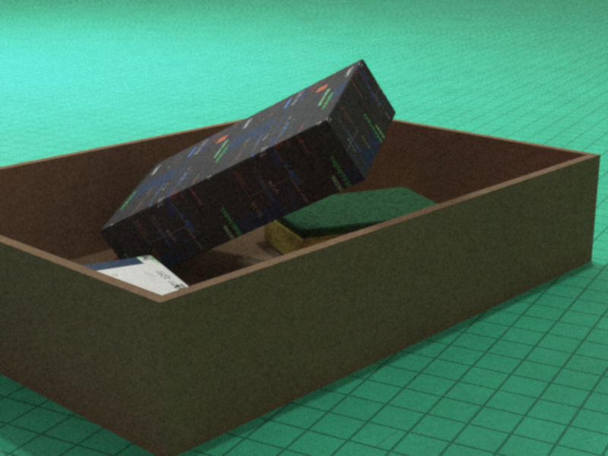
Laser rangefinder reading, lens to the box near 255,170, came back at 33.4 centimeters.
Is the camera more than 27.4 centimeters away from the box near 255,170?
yes
